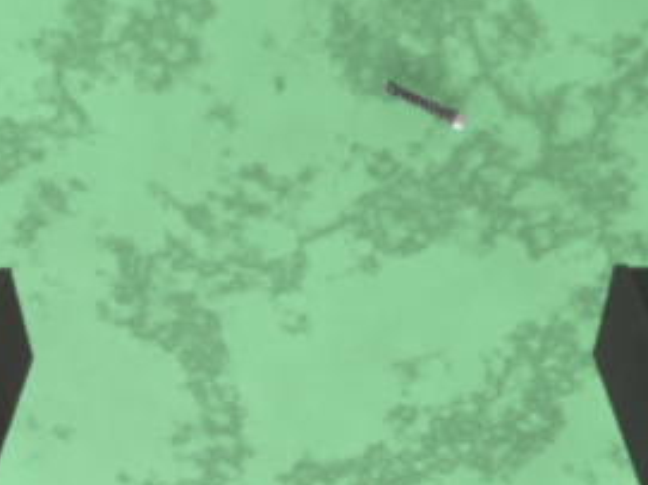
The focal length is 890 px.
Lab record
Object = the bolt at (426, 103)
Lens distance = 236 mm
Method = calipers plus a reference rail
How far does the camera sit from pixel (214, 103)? About 238 mm
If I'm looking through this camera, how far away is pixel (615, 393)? About 137 mm
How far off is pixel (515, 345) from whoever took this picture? About 281 mm
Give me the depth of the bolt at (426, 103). 236 mm
